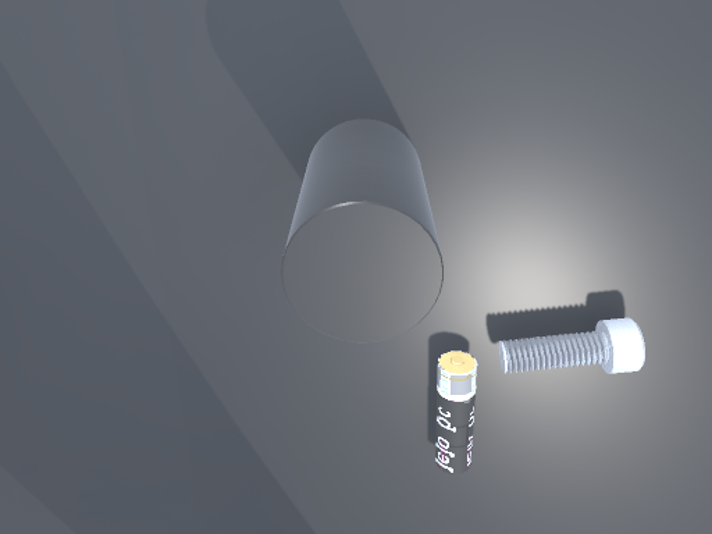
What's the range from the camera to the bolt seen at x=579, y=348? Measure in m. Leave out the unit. 0.205
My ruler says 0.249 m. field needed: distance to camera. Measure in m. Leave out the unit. 0.249
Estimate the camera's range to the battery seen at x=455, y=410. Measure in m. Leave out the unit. 0.264
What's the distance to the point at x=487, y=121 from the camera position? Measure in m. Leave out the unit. 0.219
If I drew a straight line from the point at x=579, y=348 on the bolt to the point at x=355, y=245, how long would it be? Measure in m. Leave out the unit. 0.138
